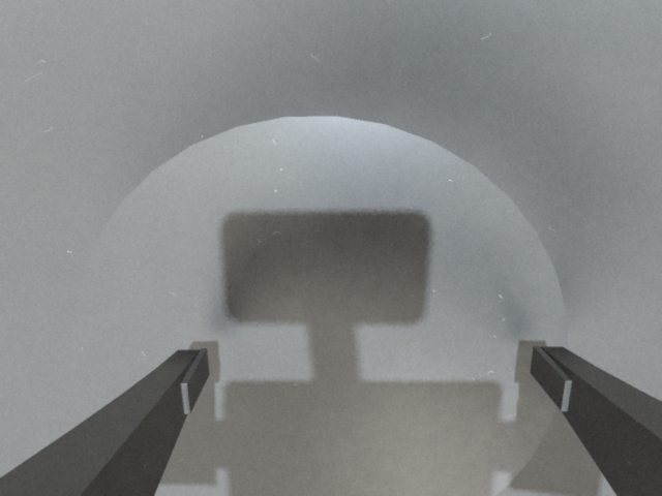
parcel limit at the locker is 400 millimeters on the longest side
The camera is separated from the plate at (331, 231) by 127 millimeters.
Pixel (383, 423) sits 144 millimeters from the camera.
